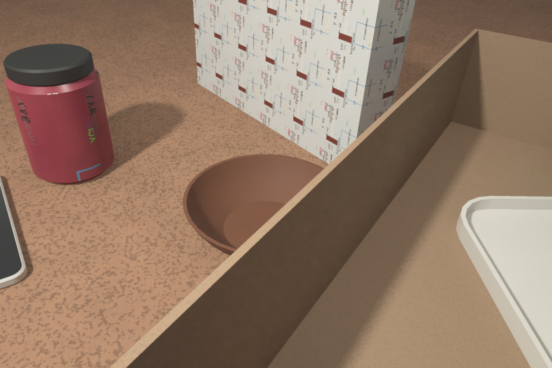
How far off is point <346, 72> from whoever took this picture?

42.5 cm.

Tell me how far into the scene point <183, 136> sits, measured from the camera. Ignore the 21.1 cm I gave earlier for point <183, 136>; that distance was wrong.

52.8 cm.

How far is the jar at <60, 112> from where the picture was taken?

39.3 cm.

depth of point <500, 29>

97.5 cm.

